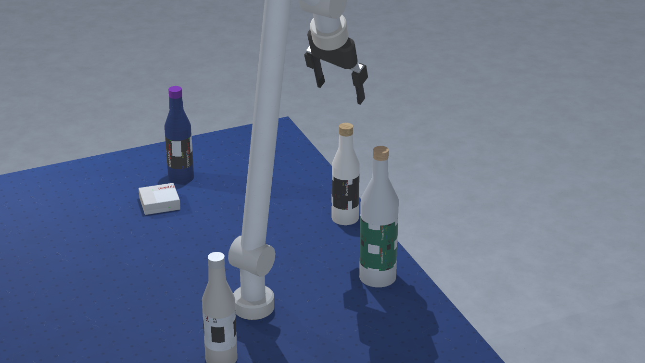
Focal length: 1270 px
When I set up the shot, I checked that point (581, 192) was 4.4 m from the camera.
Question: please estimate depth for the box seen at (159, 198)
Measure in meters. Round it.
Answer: 2.9

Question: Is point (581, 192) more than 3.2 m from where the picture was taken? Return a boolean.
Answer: True

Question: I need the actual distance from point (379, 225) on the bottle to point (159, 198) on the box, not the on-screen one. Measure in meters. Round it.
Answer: 0.6

